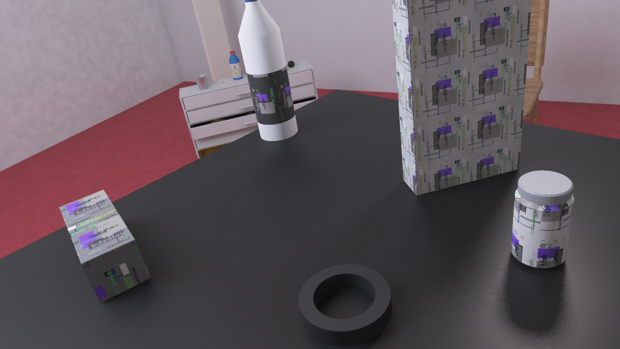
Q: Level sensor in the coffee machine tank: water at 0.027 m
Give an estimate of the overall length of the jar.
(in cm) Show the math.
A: Distance ~ 57.3 cm
Endpoints: (538, 267), (546, 170)
Span in the image = sqrt((546 - 538)**2 + (267 - 170)**2) = 97 px
Focal length ~ 470 px
True span = distance * span in the image / focal length = 57.3 * 97 / 470 = 11.8 cm
